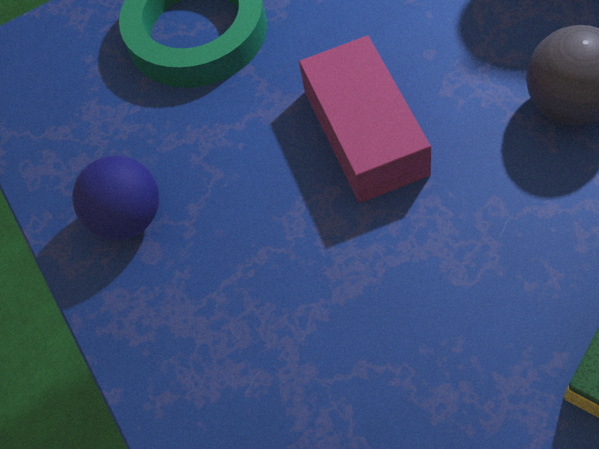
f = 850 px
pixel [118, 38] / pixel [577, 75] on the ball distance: 35.7 cm
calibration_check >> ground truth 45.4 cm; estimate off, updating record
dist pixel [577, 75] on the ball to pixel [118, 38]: 45.4 cm
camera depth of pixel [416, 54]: 80.8 cm
